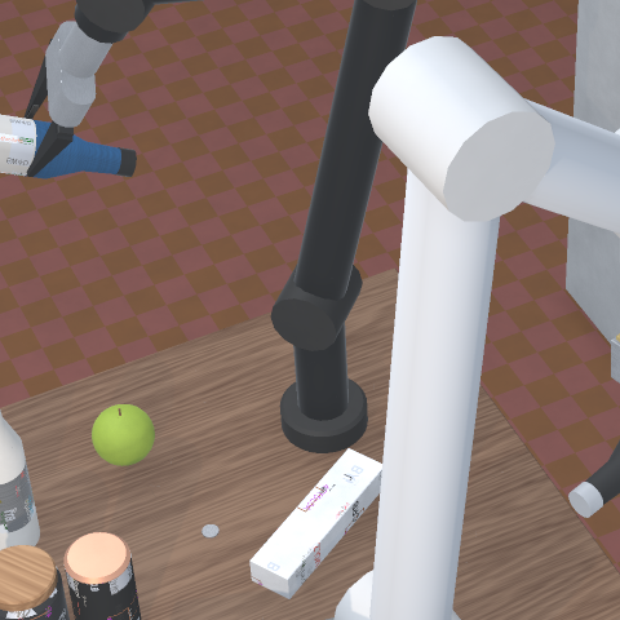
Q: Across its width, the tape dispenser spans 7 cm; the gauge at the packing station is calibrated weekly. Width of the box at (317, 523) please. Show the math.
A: Depth ≈ 234.4 cm
Opposite edges: (299, 507), (338, 540)
Apparent size = √((338 - 299)² + (540 - 507)²) = 51 px
Focal length ≈ 2220 px
True size = depth × apparent size / focal length = 234.4 × 51 / 2220 = 5.4 cm
